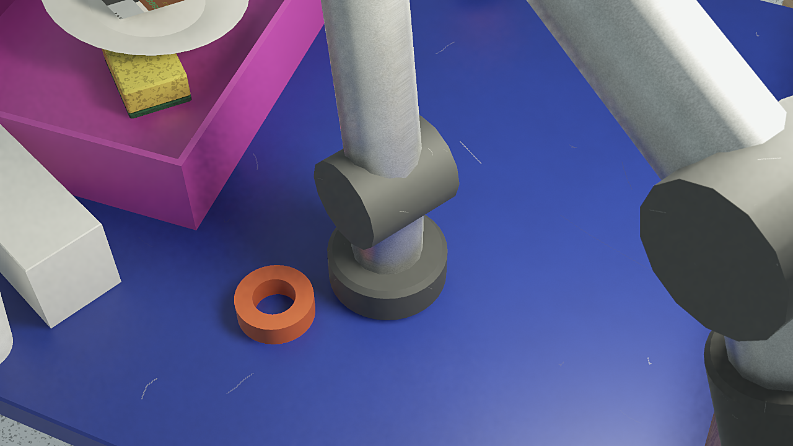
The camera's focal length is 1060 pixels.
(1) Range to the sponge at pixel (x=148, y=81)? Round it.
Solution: Roughly 90 cm.
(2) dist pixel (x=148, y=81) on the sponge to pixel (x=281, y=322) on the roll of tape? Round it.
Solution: Approximately 27 cm.
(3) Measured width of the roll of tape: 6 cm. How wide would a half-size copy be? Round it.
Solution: It works out to 3 cm.
